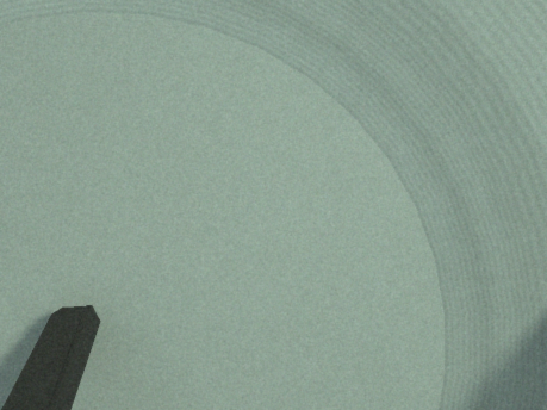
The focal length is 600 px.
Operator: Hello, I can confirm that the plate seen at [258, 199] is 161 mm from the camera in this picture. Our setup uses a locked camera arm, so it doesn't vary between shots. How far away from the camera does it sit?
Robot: 161 mm.
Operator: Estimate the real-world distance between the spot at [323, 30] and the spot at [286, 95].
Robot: About 20 mm.
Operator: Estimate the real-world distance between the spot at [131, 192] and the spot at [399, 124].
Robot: About 72 mm.
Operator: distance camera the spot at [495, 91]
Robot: About 150 mm.
